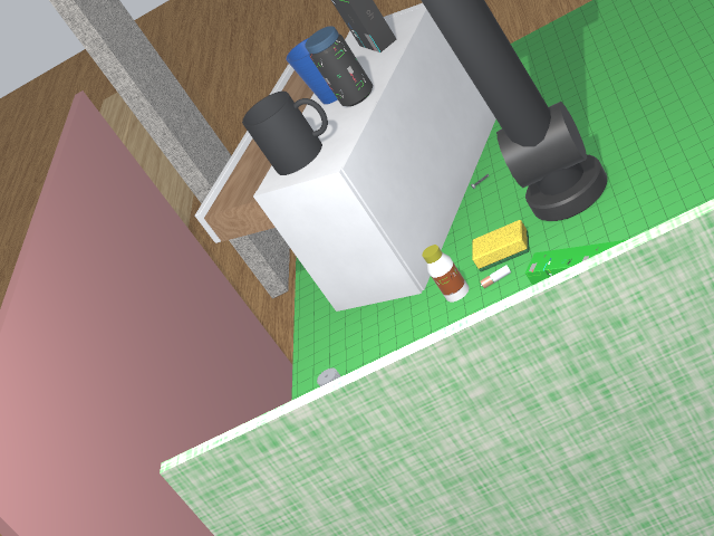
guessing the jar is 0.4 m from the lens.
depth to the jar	2.3 m
